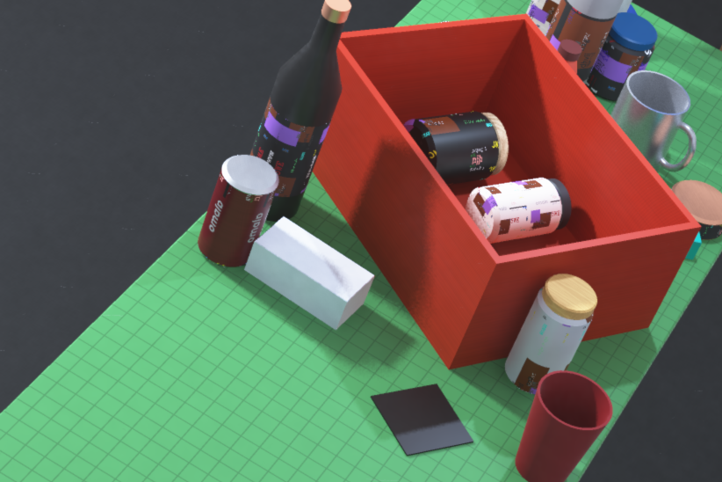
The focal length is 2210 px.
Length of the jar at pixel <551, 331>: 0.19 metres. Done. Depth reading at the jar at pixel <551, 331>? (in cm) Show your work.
Actual size = 19.0 cm (from the question)
Edges: (523, 389), (579, 278)
Size in pixels = √((579 − 523)² + (389 − 278)²) = 124 px
Depth = focal length × actual size / size in pixels = 2210 × 19.0 / 124 = 338.6 cm
